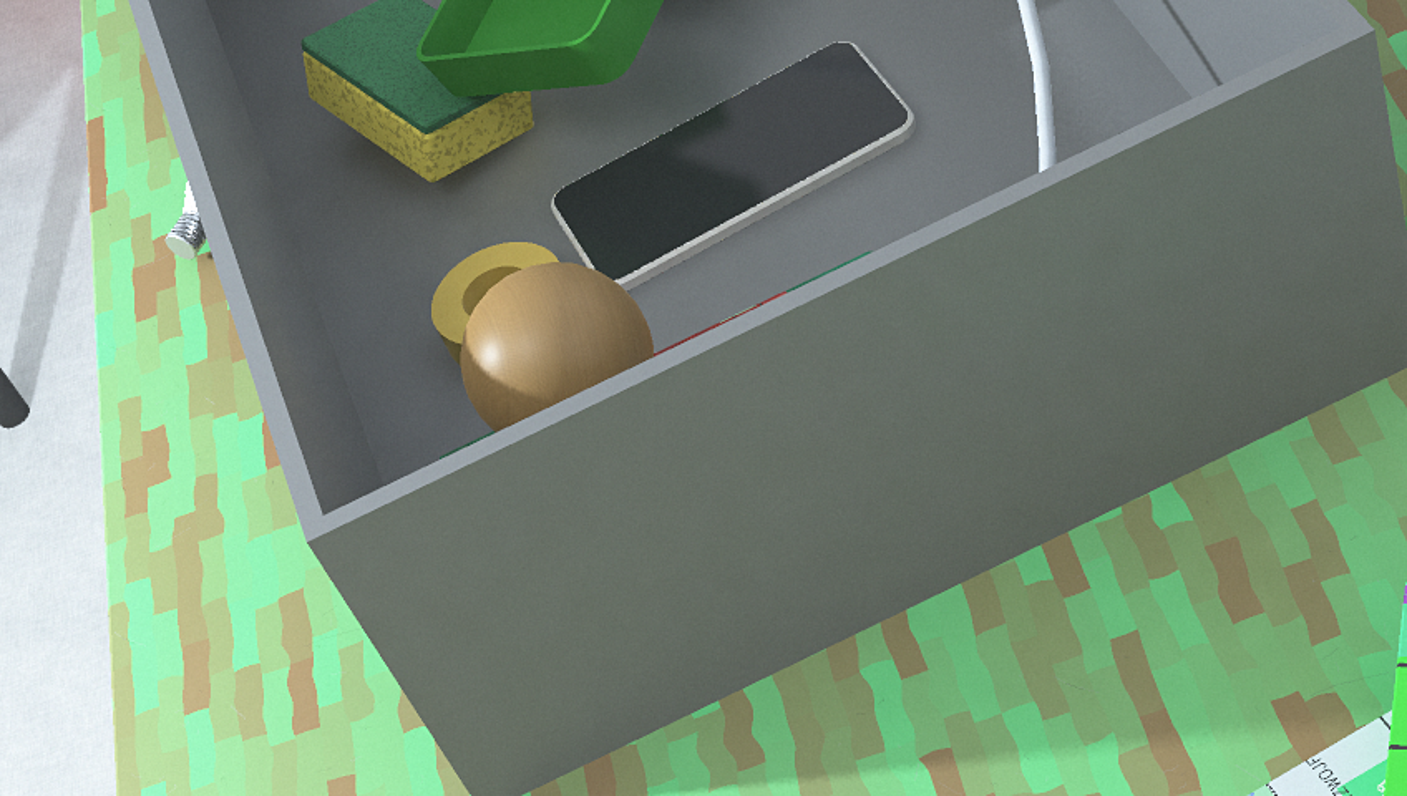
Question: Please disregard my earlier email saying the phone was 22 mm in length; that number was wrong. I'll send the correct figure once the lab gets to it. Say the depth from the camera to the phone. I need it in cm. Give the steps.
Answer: True span ~ 15.8 cm
Opposite edges: (577, 249), (886, 81)
Span in the image = sqrt((886 - 577)**2 + (249 - 81)**2) = 352 px
Focal length ~ 2730 px
Distance = focal length * true span / span in the image = 2730 * 15.8 / 352 = 122.5 cm
